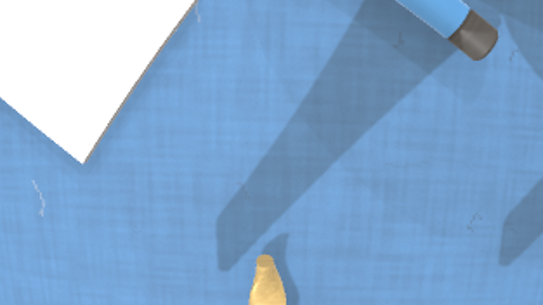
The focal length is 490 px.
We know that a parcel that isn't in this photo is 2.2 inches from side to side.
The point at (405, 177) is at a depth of 5 inches.
